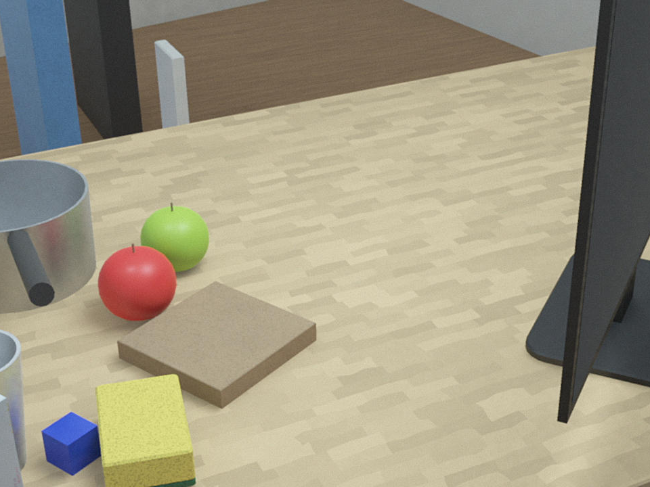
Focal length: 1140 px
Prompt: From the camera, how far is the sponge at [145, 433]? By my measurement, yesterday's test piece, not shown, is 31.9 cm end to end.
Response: 94 cm

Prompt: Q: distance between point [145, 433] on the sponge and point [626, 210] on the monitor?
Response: 43.5 cm

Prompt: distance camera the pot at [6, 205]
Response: 129.1 cm

